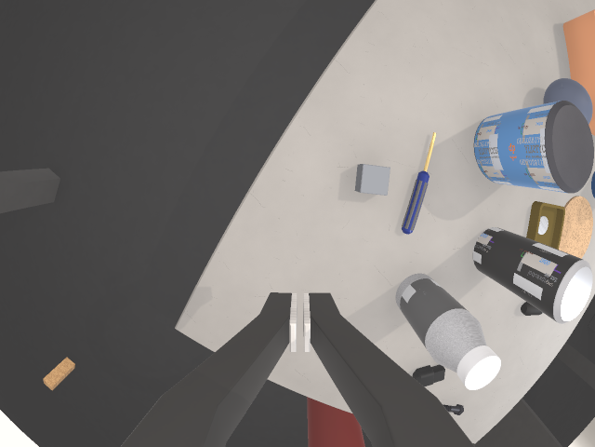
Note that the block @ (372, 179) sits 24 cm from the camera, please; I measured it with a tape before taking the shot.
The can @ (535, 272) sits 17.4 cm from the camera.
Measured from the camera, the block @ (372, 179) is 24 cm away.
